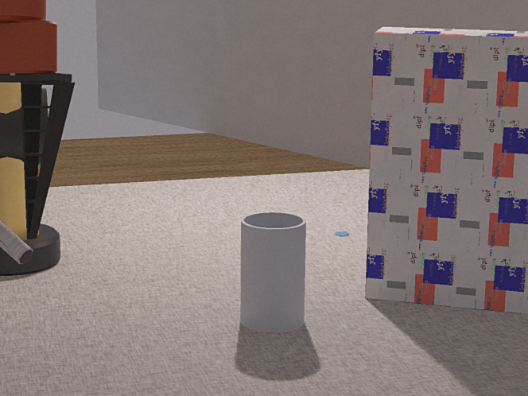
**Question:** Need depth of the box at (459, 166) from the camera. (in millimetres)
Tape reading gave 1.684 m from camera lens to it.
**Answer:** 1684

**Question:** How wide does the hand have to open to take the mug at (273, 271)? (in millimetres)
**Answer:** 84

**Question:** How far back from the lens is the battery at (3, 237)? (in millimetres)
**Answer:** 1194

